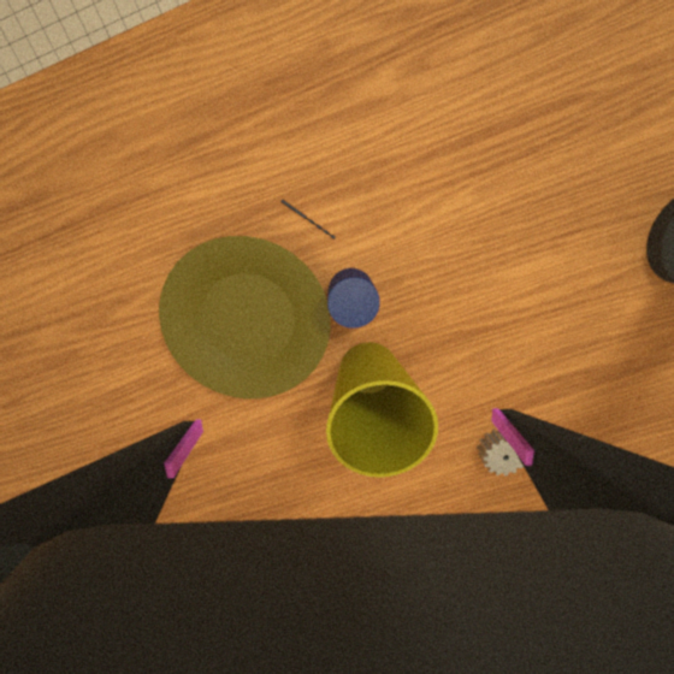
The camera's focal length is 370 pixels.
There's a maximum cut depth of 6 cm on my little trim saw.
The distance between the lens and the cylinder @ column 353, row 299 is 30.4 cm.
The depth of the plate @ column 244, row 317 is 35.5 cm.
